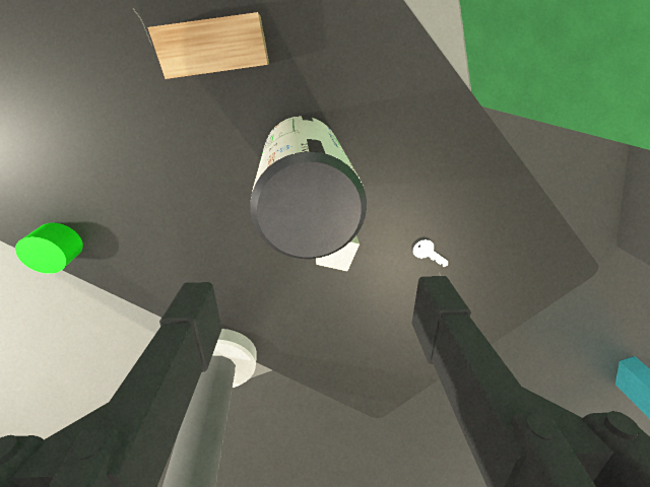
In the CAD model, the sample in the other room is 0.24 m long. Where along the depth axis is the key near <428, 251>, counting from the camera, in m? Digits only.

0.343

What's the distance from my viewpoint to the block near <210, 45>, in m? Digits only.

0.213

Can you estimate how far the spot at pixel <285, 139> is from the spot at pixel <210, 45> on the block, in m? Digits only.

0.089

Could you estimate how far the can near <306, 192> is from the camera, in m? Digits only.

0.169

